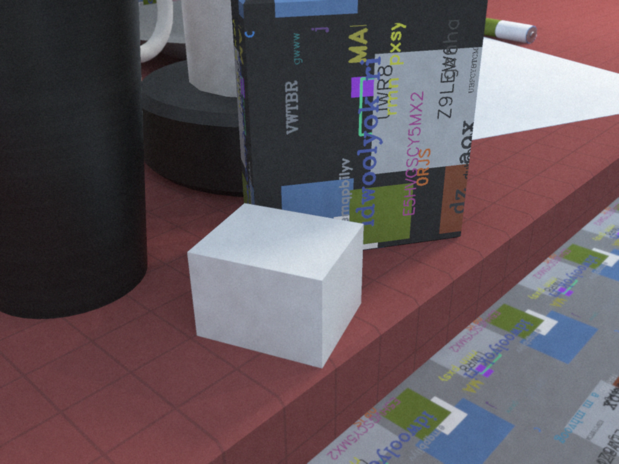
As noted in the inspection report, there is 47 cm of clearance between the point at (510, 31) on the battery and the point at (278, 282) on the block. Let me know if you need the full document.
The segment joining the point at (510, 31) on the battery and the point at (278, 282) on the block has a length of 47 cm.
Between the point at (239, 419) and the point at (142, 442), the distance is 2 cm.
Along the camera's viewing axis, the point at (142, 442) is 15 cm out.
